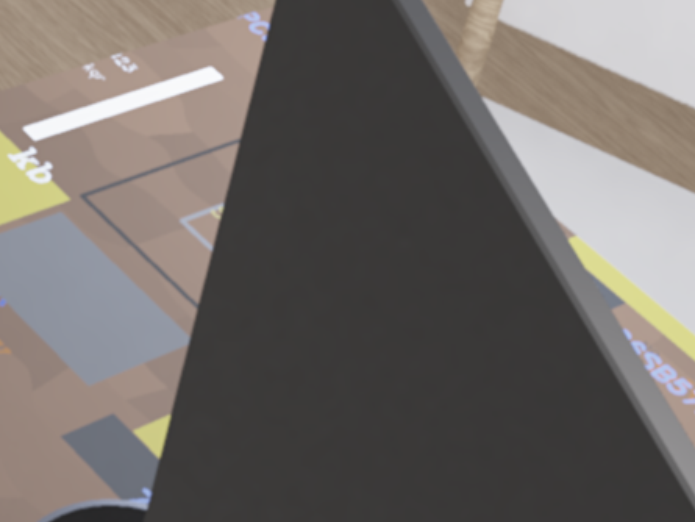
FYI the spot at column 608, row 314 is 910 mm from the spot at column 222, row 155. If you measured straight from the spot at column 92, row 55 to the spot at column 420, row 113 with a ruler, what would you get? 2671 mm
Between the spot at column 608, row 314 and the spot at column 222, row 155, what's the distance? 910 mm
